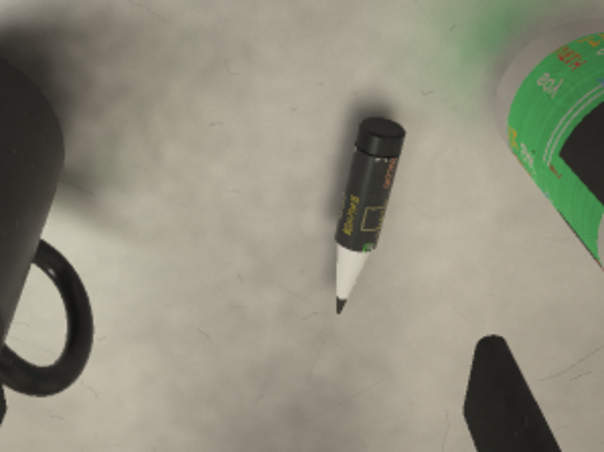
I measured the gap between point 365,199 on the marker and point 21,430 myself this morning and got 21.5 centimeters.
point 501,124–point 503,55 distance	2.6 centimeters.
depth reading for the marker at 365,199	28.9 centimeters.
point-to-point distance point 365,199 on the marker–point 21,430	21.5 centimeters.
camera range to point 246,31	26.3 centimeters.
